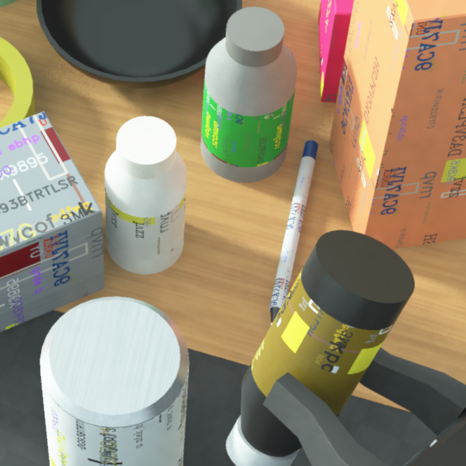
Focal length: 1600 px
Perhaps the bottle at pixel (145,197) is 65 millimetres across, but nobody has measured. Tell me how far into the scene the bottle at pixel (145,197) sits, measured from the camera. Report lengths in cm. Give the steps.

Real size: about 4.1 cm
Opposite edges: (105, 195), (185, 195)
Size in the image = 185 - 105 = 80 px
Distance from the camera = focal length * real size / size in the image = 1600 * 4.1 / 80 = 82.0 cm
